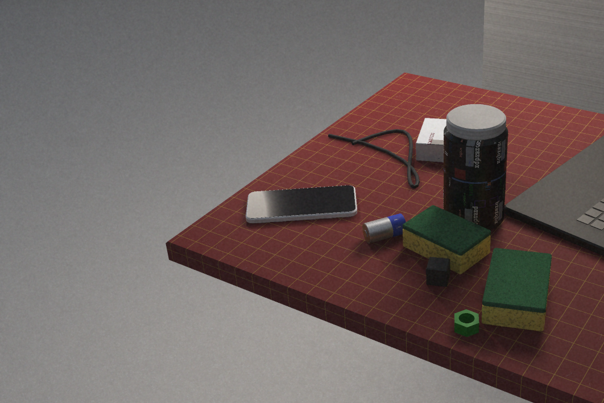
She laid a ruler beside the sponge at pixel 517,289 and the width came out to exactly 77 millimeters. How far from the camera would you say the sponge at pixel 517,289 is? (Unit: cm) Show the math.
Real size ~ 7.7 cm, as given
Endpoints: (485, 285), (548, 292)
Size in pixels = sqrt((548 - 485)**2 + (292 - 285)**2) = 63 px
Focal length ~ 850 px
Distance = focal length * real size / size in pixels = 850 * 7.7 / 63 = 103.9 cm
